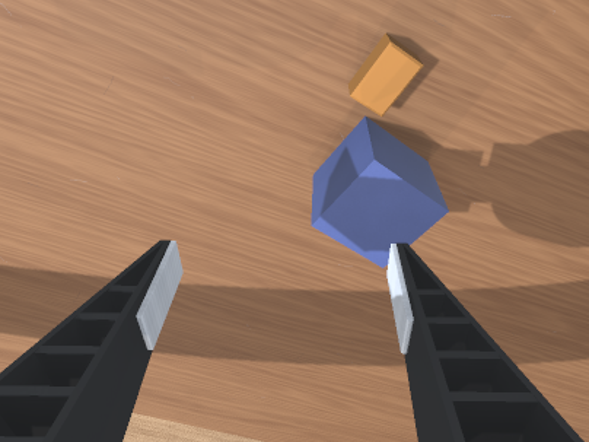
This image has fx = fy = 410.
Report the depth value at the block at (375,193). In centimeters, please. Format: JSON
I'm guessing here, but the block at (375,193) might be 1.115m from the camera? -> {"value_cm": 17.6}
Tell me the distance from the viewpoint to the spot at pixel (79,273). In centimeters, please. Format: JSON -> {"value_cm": 28.2}
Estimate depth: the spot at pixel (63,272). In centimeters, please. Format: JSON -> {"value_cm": 28.2}
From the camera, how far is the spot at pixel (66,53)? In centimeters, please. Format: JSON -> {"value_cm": 19}
